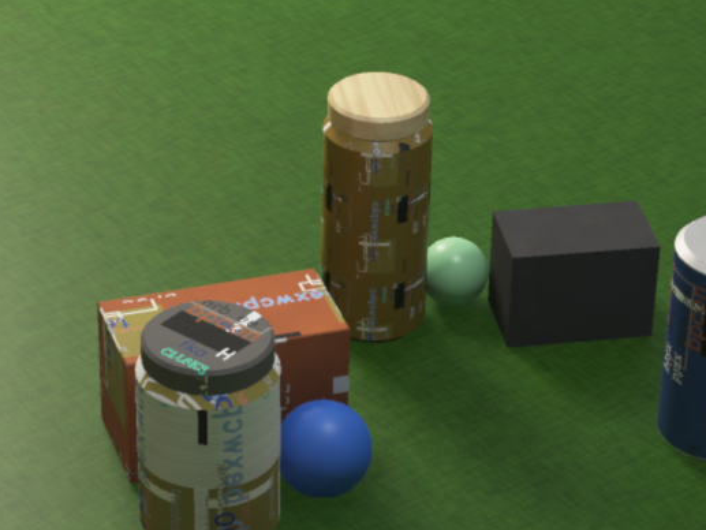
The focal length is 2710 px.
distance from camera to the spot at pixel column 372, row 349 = 1.53 meters.
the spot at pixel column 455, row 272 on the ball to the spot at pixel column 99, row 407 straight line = 0.22 meters.
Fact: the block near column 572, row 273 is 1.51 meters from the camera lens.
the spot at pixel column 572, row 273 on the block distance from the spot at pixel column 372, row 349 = 0.12 meters.
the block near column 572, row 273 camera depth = 1.51 meters.
